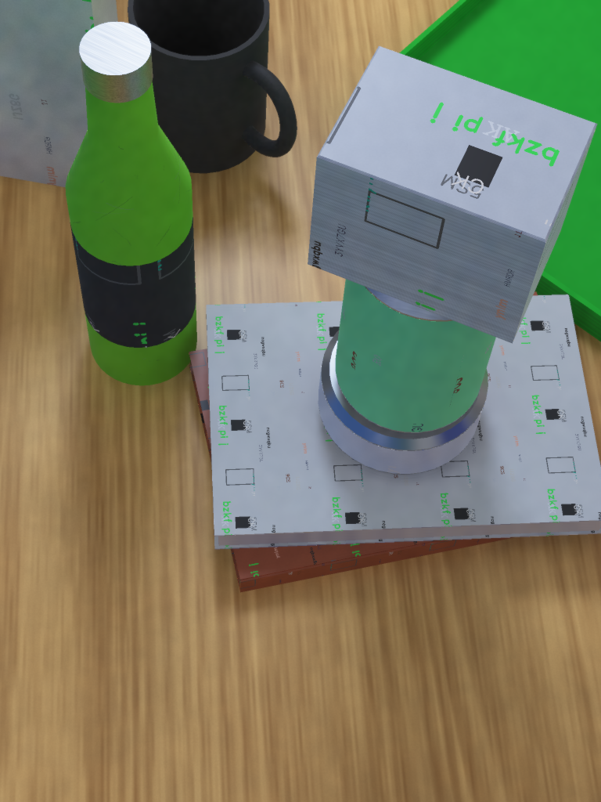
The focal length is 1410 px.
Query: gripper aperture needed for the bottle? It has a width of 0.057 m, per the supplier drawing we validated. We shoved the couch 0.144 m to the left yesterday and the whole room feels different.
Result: 0.057 m.
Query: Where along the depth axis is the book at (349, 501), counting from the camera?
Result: Approx. 0.691 m.
